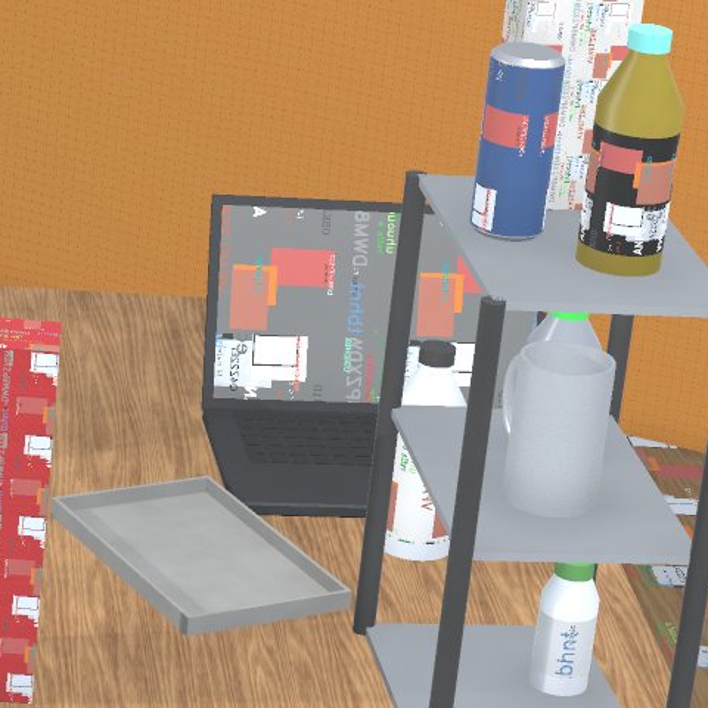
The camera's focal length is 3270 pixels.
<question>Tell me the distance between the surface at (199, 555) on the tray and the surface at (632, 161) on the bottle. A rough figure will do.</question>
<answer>It comes to 0.6 m.</answer>
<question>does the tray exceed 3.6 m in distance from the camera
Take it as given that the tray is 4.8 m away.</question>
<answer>Yes</answer>
